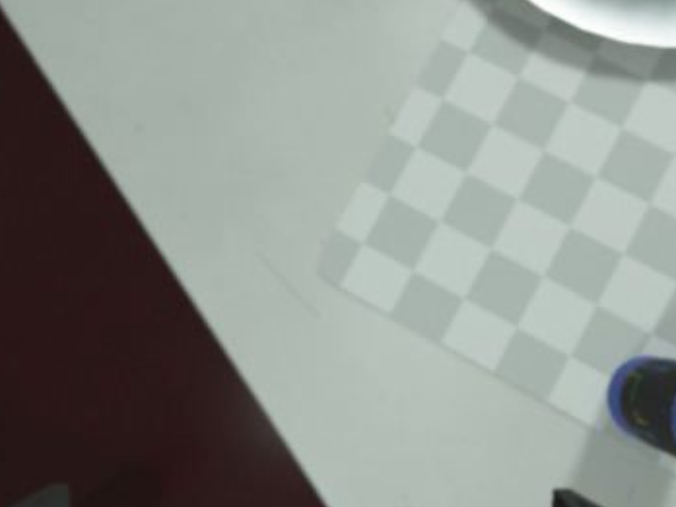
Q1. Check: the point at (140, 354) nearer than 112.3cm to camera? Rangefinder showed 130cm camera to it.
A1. No.

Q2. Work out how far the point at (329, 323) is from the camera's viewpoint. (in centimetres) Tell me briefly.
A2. The camera is 43.1cm from the point at (329, 323).

